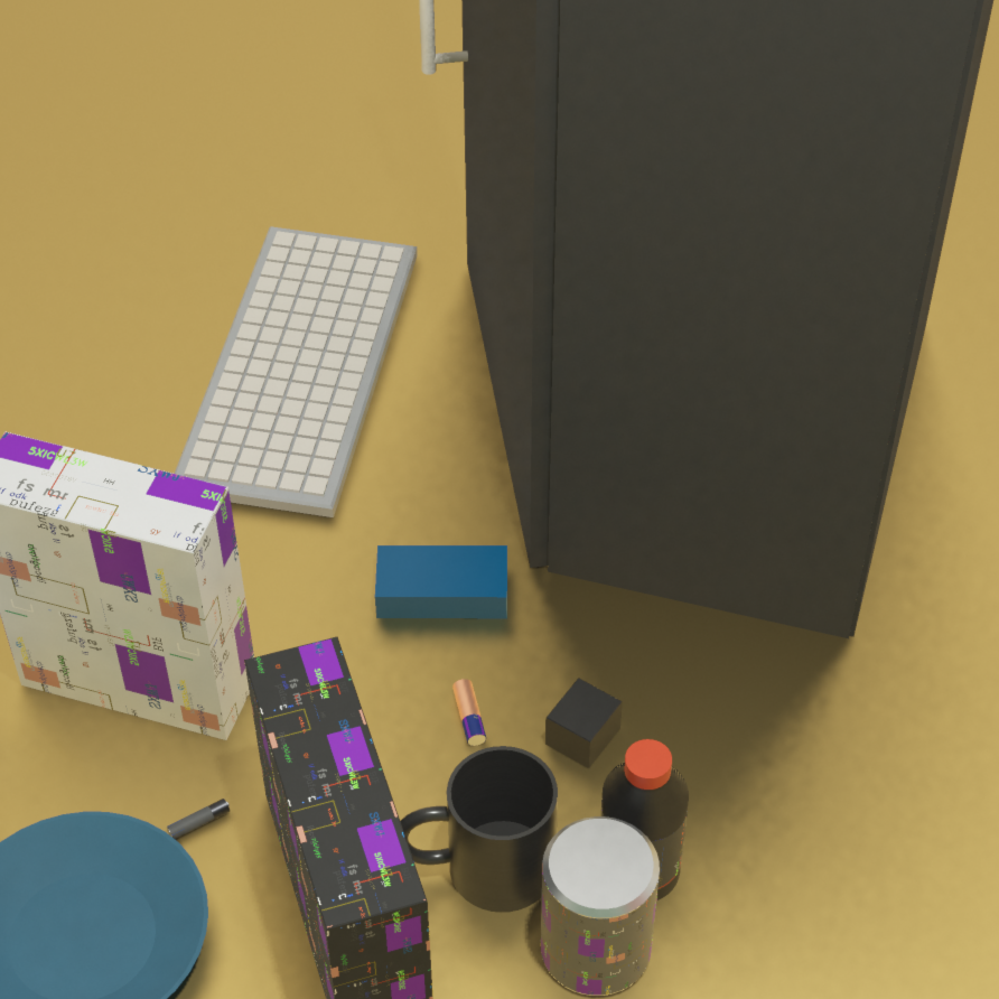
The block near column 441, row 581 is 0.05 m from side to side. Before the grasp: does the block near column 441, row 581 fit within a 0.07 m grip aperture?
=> Yes.
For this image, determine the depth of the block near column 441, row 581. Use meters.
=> ~1.46 m.
